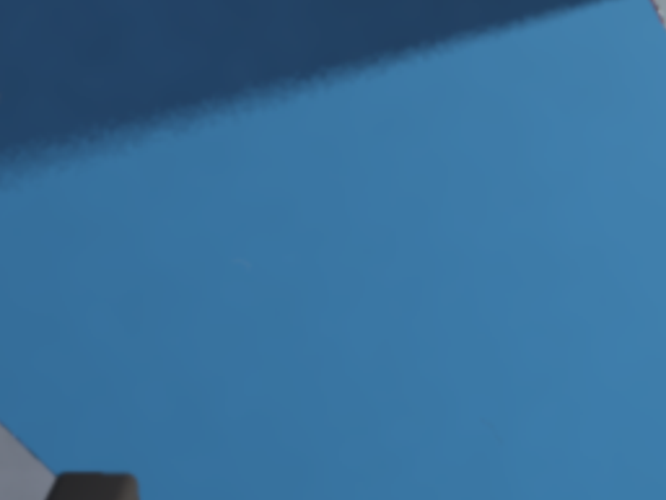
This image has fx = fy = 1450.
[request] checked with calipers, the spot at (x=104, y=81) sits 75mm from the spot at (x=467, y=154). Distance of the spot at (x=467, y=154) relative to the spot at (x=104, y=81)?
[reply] 75mm.
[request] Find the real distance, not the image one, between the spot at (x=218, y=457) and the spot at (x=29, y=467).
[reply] Around 994mm.
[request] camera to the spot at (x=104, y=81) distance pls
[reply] Around 298mm.
